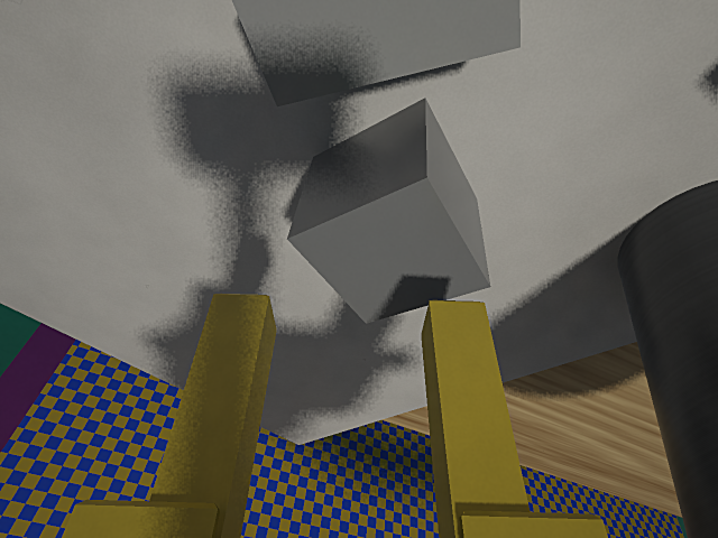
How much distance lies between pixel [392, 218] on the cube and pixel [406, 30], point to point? Around 0.042 m.
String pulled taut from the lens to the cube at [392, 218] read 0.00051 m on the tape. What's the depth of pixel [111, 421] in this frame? Around 0.512 m.
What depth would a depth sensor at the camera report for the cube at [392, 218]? I think there's been a mix-up: it looks like 0.108 m, not 0.00051 m.
